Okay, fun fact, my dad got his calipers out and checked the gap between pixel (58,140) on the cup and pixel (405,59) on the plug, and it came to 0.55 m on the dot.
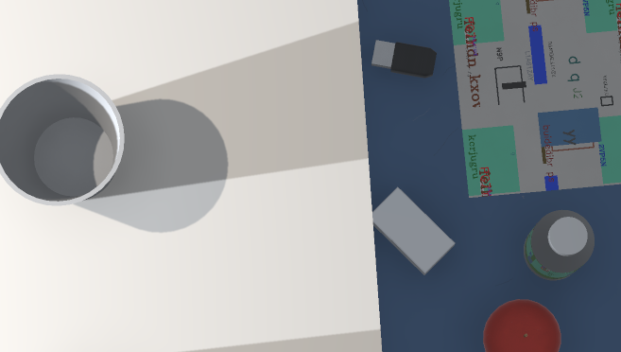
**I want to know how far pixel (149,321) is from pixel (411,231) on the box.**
0.49 m

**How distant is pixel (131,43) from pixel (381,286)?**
0.53 m

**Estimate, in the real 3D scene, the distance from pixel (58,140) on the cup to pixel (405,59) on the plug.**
0.55 m

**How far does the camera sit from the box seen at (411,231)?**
2.2 m

